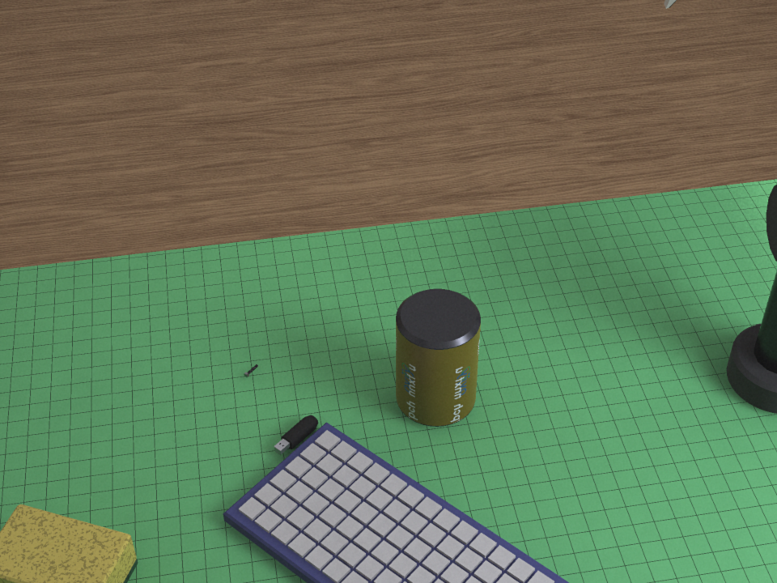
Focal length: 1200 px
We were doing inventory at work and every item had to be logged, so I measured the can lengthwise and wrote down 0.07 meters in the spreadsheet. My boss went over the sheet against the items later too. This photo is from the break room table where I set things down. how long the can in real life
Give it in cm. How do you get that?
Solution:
Actual span: about 7.0 cm (as stated)
There's nothing to calculate: the length is 7.0 cm.
